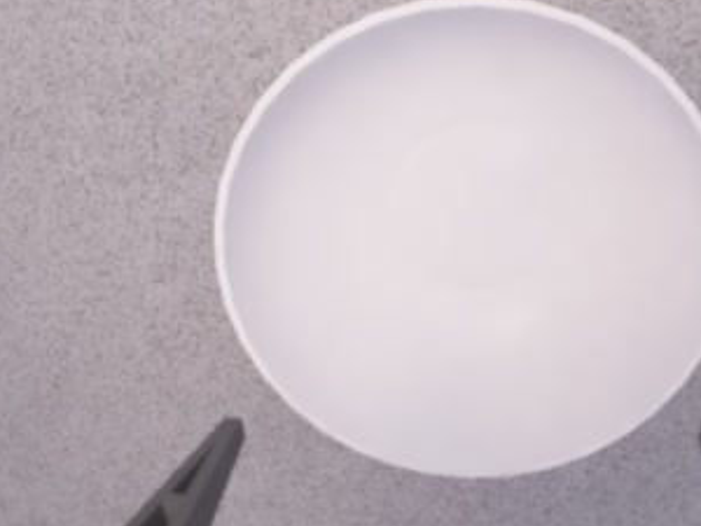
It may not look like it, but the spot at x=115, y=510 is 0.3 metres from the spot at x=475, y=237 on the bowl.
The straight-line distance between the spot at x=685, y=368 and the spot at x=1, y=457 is 0.42 metres.
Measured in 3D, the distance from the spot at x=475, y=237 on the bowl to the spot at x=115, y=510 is 0.3 metres.
